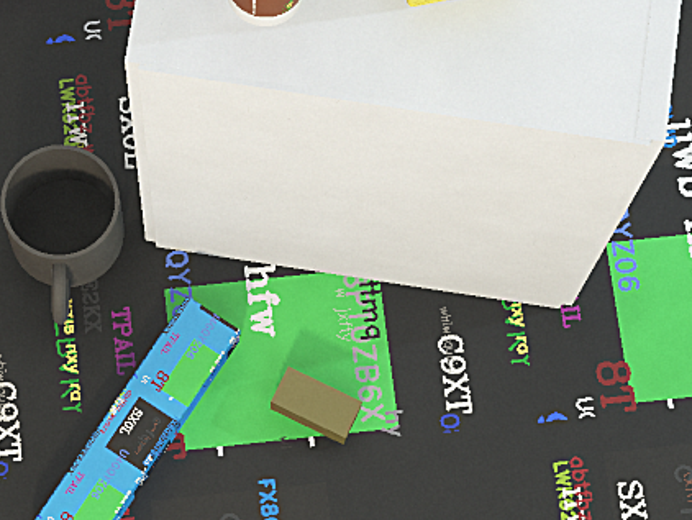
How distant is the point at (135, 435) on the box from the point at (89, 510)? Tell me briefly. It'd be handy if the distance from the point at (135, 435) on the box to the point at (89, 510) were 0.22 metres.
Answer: Somewhere around 0.06 metres.
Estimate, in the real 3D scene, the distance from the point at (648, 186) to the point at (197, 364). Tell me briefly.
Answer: 0.36 metres or so.
